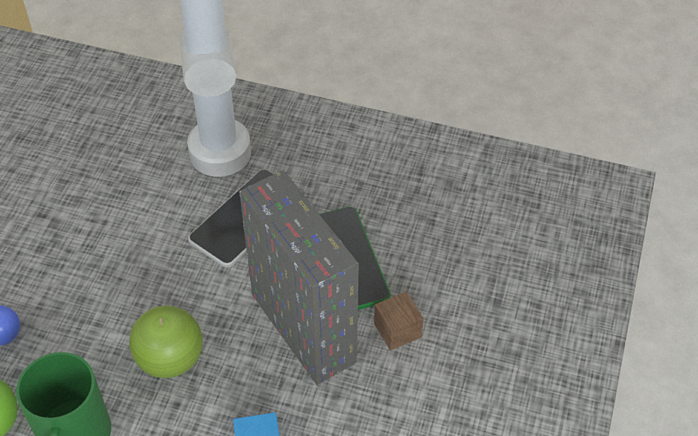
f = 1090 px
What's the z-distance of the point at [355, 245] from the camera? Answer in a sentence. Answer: In camera coordinates, the point at [355, 245] has a depth of 1377 mm.
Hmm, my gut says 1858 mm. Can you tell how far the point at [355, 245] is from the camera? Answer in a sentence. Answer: The distance between the lens and the point at [355, 245] is 1377 mm.
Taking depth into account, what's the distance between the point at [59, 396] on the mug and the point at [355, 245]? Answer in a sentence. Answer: The straight-line distance between the point at [59, 396] on the mug and the point at [355, 245] is 404 mm.
